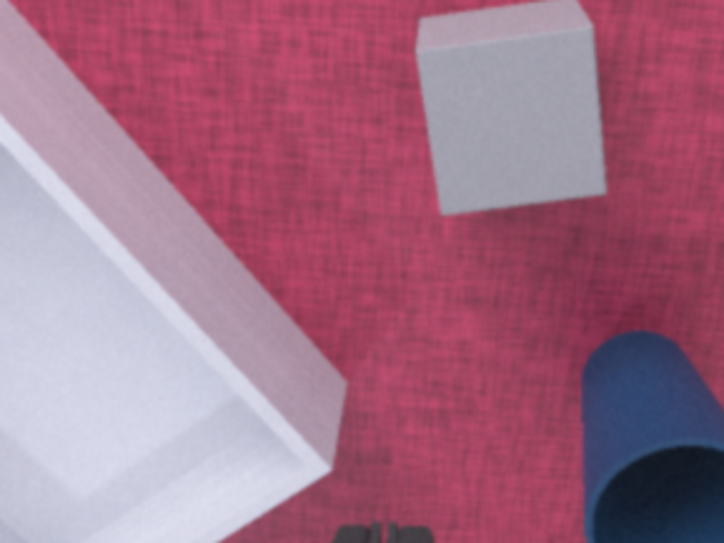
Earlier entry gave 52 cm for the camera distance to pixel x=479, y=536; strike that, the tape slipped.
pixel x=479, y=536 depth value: 53.9 cm
